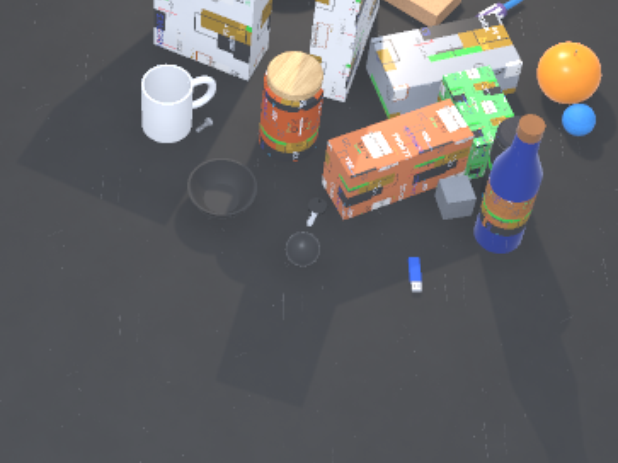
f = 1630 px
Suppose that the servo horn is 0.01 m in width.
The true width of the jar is 0.07 m.
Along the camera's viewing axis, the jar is 2.03 m out.
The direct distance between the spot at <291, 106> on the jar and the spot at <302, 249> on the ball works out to 0.18 m.
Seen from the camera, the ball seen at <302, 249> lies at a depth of 2.01 m.
